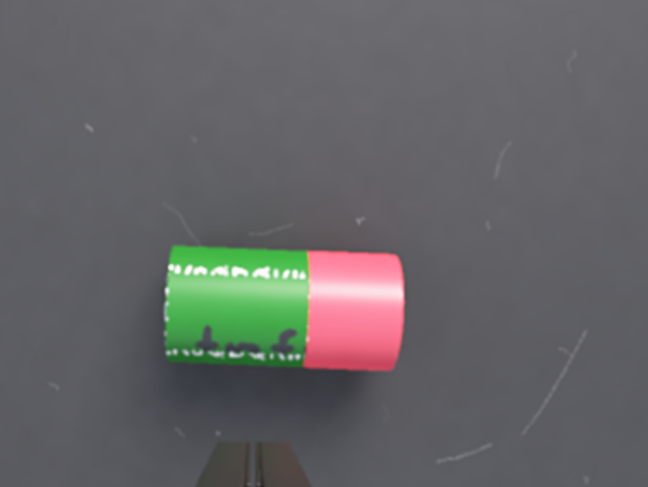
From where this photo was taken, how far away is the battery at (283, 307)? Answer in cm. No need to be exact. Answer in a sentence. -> In camera coordinates, the battery at (283, 307) has a depth of 17 cm.
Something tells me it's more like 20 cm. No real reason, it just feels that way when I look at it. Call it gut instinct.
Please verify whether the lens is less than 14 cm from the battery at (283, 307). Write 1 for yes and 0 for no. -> 0
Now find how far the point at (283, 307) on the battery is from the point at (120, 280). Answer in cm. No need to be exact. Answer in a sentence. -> Between the point at (283, 307) on the battery and the point at (120, 280), the distance is 5 cm.
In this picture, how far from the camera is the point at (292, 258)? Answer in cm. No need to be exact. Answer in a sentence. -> The camera depth at the point at (292, 258) is 18 cm.
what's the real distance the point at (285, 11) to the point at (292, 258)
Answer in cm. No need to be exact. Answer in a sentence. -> Measured in 3D, the distance from the point at (285, 11) to the point at (292, 258) is 6 cm.
